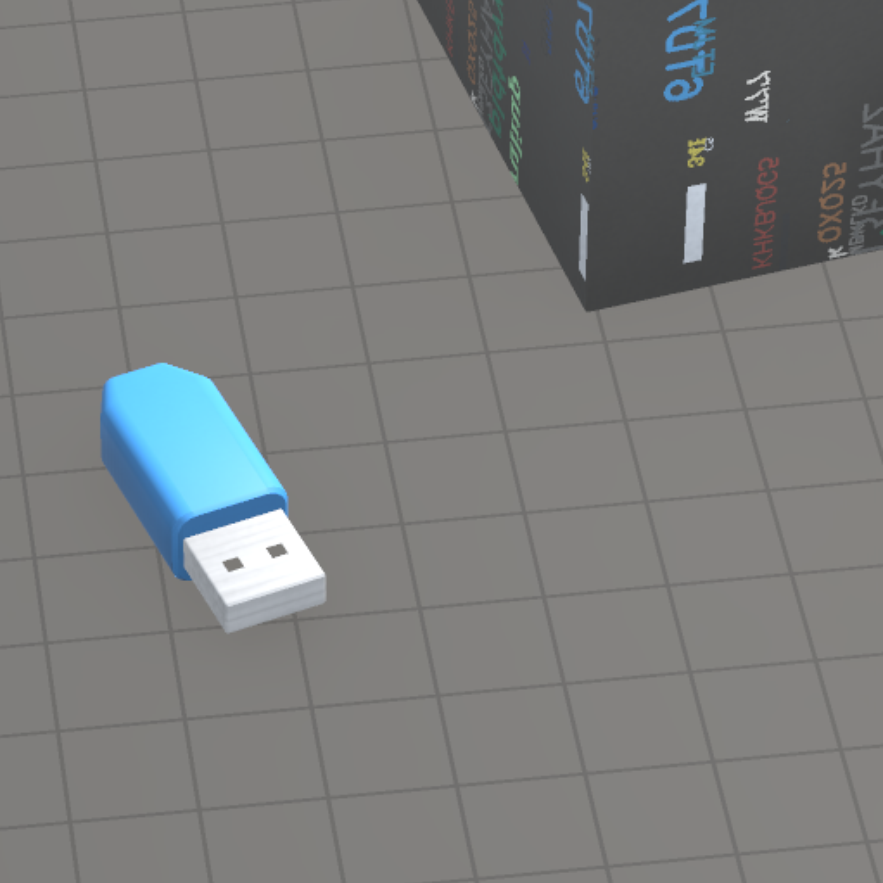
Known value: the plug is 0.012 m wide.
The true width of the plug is 0.012 m.
